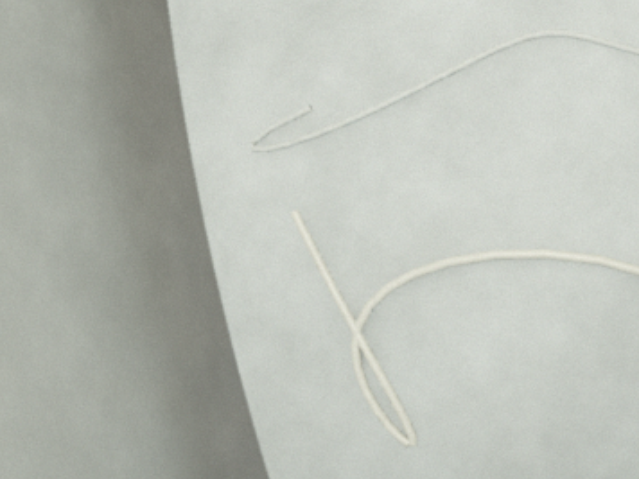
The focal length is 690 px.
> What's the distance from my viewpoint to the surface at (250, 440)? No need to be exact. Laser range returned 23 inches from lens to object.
23 inches.
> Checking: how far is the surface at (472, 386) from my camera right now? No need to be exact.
16 inches.
